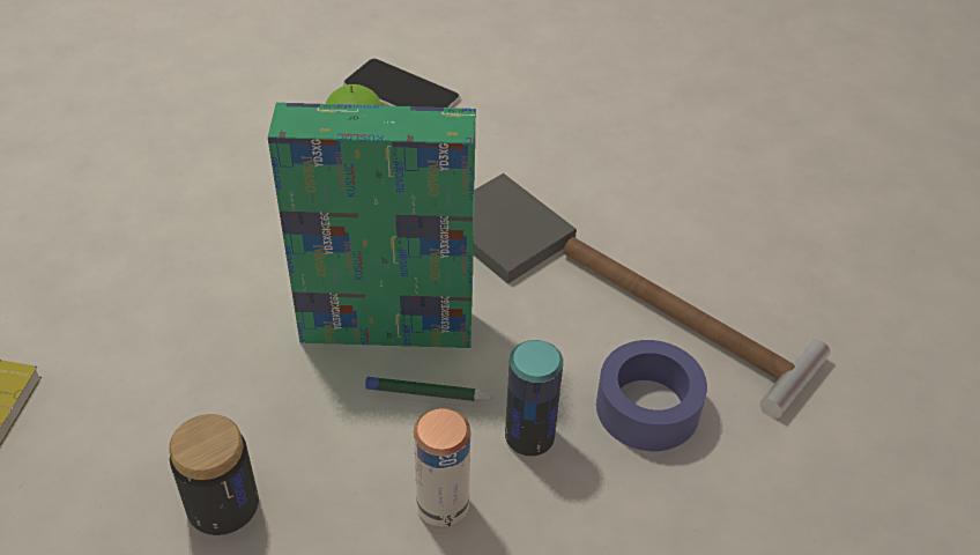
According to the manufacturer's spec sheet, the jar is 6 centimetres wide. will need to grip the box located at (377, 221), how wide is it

17 centimetres

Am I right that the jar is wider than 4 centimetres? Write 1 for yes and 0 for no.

1

